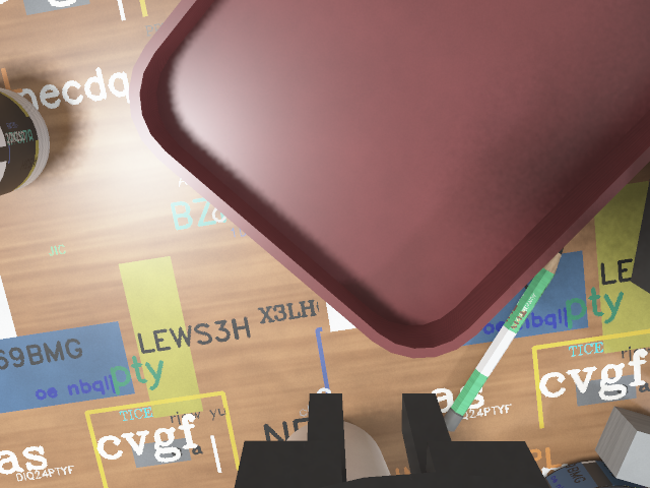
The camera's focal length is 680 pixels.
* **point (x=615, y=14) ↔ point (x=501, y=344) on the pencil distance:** 18.1 centimetres
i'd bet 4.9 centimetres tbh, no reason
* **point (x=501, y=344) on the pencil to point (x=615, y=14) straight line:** 18.1 centimetres
